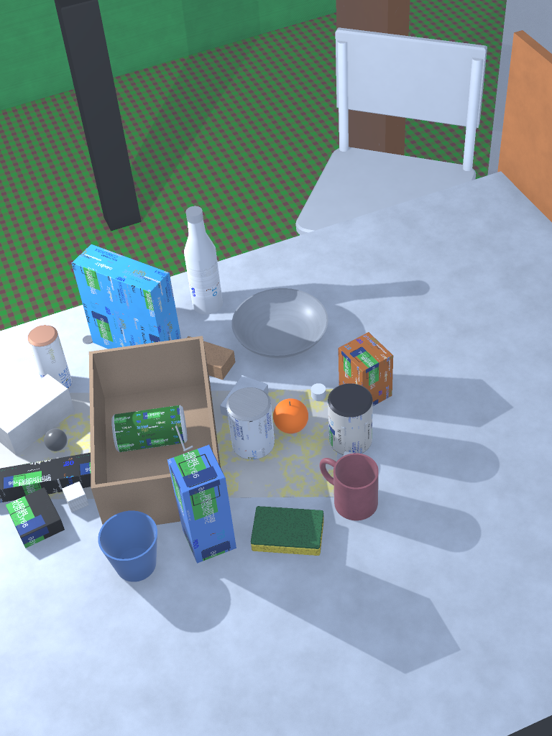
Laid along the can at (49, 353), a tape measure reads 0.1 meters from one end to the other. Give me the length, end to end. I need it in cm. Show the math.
True span ≈ 10.0 cm (from the question)
There's nothing to calculate: the length is 10.0 cm.
